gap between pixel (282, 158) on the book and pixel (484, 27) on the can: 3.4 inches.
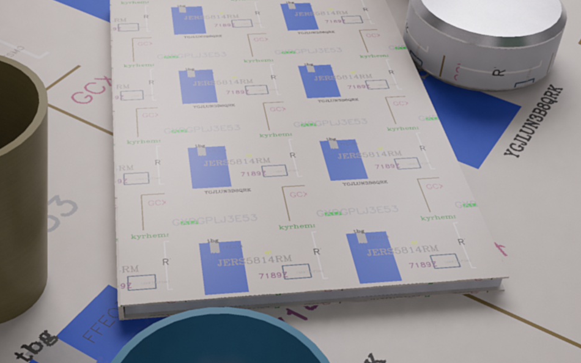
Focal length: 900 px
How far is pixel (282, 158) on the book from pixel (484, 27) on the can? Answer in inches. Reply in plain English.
Going straight from pixel (282, 158) on the book to pixel (484, 27) on the can covers 3.4 inches.
